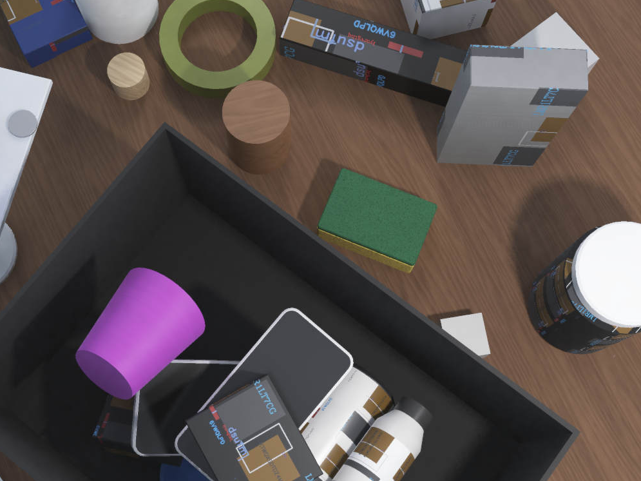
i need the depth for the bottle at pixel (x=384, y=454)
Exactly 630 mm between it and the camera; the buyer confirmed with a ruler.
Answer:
630 mm from the camera.
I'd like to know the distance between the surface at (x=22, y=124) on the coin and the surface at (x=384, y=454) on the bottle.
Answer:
It comes to 349 mm.
